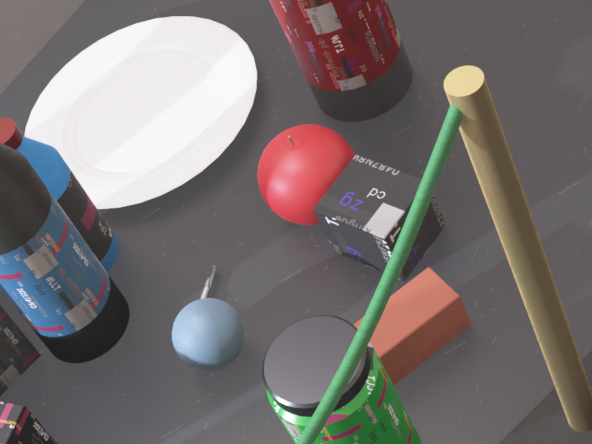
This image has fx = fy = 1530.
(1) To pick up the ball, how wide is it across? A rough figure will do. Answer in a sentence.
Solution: For the ball, the width is 6 cm.
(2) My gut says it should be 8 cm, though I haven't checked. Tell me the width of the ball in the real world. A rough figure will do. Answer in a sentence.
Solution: In reality, the ball is 6 cm wide.
